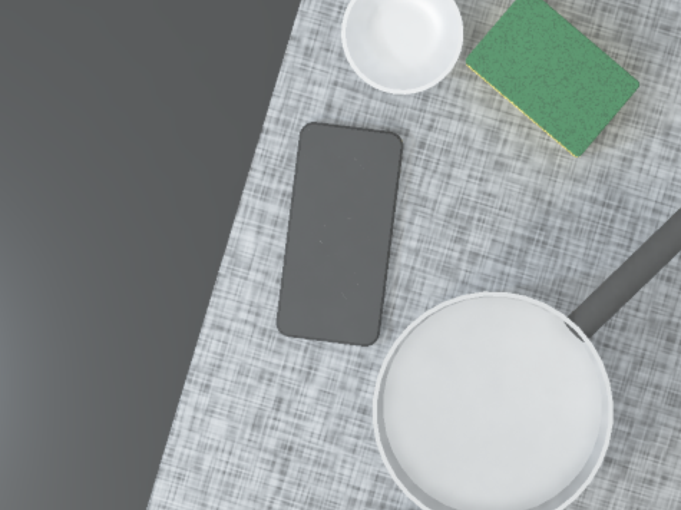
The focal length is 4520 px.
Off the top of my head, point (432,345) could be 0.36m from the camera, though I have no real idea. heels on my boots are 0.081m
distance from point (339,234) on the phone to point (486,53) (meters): 0.17
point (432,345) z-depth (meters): 3.28
